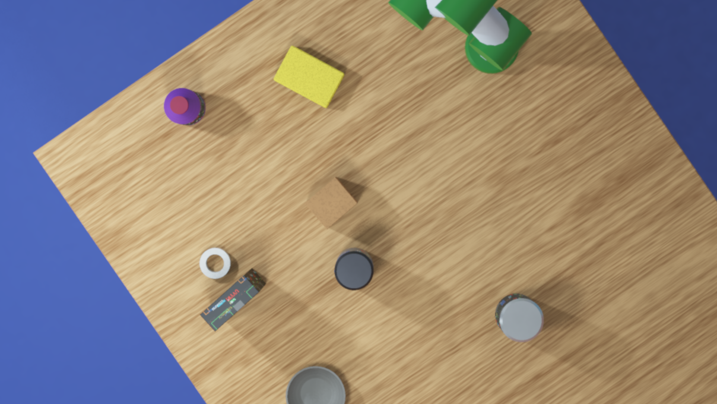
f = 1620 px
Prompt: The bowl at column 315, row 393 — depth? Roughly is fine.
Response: Approx. 9 feet

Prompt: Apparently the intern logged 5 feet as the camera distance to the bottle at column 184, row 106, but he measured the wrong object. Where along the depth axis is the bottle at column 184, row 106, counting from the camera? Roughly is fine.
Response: Approx. 9 feet

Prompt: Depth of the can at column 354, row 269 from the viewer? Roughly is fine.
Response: Approx. 9 feet

